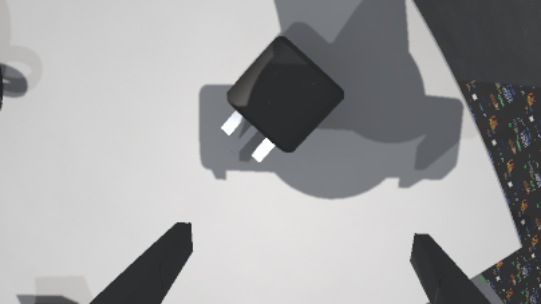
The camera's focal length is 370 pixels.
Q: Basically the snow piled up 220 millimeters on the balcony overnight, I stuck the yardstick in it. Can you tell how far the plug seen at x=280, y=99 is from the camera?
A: 169 millimeters.
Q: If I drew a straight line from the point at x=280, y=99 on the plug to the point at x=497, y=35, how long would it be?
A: 522 millimeters.
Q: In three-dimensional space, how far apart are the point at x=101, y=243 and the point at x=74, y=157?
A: 62 millimeters.
